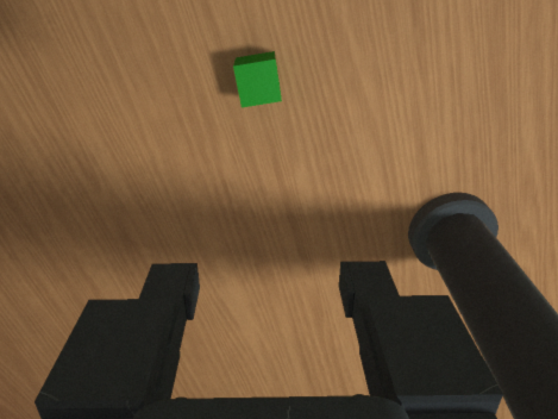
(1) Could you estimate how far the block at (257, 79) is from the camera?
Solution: 14.3 inches
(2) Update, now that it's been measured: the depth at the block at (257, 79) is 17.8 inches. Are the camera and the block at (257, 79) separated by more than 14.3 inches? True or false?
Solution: True
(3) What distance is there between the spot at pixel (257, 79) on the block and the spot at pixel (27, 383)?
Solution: 25.5 inches
